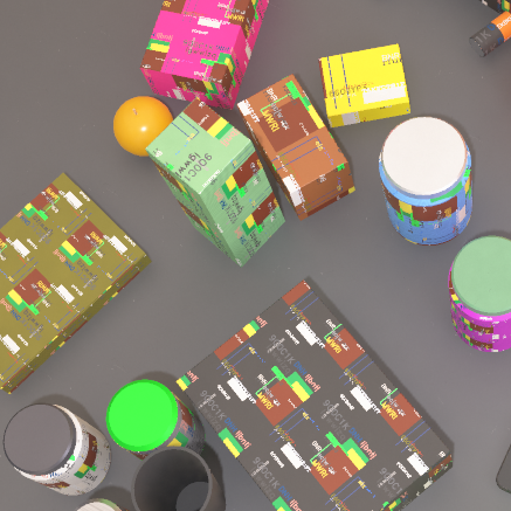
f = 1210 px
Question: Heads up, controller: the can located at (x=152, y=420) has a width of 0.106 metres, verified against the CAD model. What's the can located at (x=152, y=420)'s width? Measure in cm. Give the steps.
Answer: Actual span = 10.6 cm (from the question)
Answer: 10.6 cm
